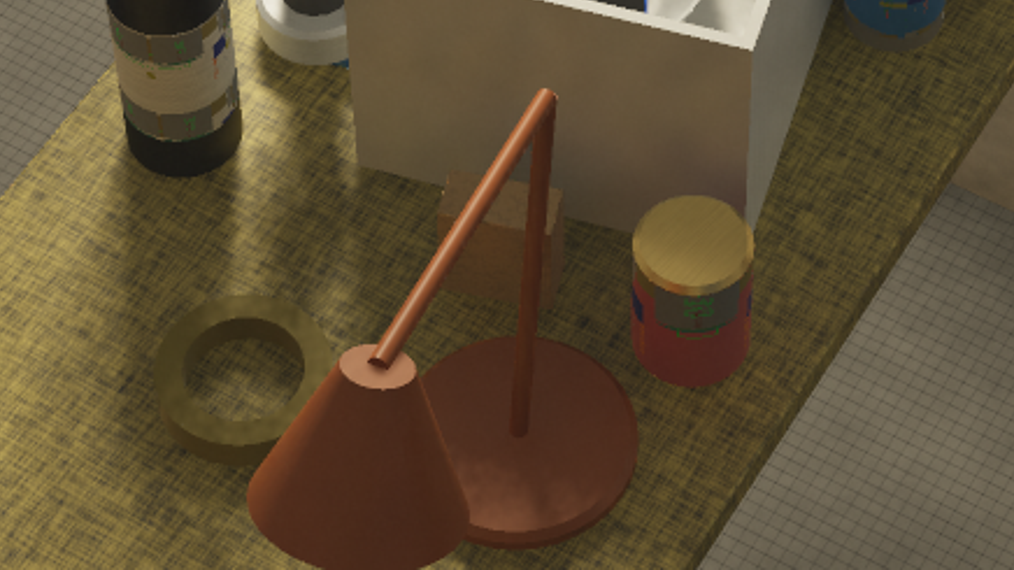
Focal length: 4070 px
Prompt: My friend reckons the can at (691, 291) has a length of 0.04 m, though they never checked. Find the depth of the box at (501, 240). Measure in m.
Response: about 2.52 m

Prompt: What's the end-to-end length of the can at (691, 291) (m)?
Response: about 0.12 m

